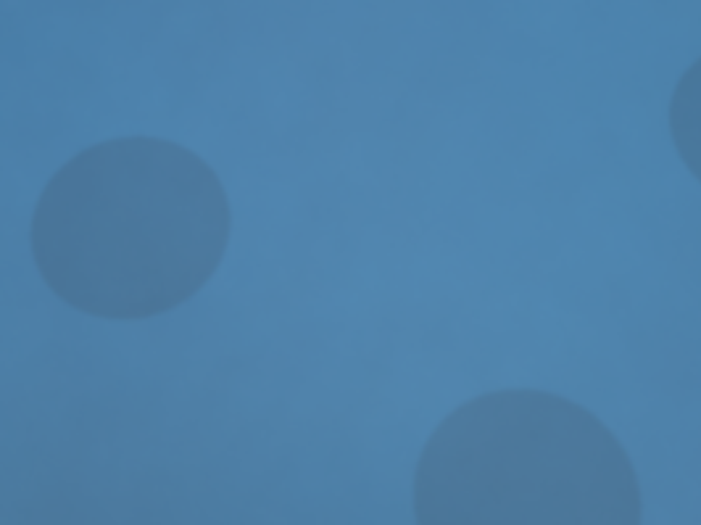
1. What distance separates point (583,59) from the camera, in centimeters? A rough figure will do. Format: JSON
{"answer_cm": 13}
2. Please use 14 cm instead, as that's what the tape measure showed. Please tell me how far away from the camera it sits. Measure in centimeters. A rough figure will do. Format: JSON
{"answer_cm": 14}
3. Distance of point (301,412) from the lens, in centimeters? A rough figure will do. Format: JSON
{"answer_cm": 12}
